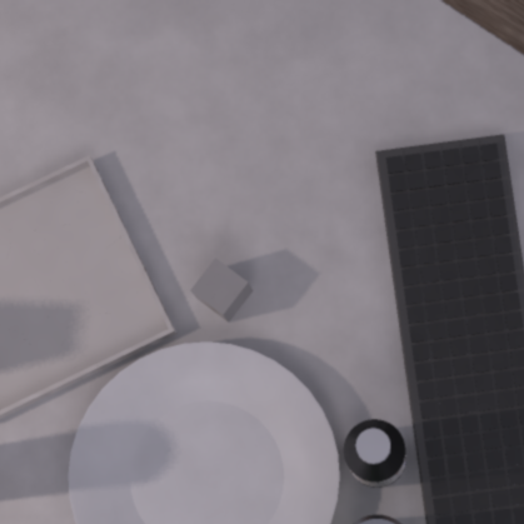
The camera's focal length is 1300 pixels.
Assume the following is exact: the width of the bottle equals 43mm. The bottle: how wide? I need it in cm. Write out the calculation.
True size ≈ 4.3 cm (as stated)
Answer: 4.3 cm
